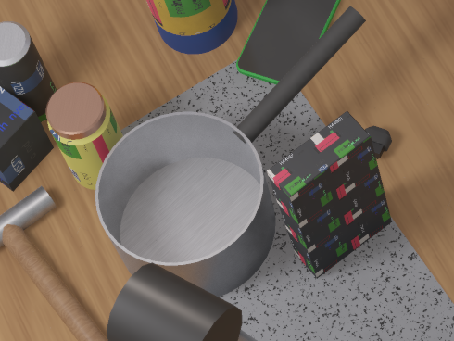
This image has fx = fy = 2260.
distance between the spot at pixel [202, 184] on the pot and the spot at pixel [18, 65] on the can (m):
0.2
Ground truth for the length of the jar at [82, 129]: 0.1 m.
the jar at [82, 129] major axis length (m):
0.1
